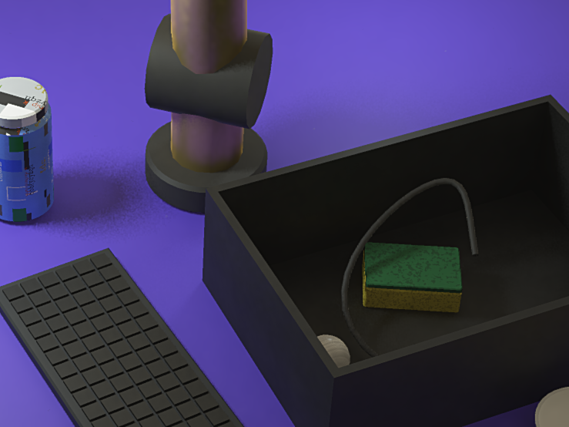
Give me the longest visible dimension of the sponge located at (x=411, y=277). Maybe 0.09 m.
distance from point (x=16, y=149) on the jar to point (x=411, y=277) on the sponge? Estimated: 0.4 m.
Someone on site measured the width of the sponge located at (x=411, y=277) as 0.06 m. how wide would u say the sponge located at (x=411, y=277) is 0.06 m
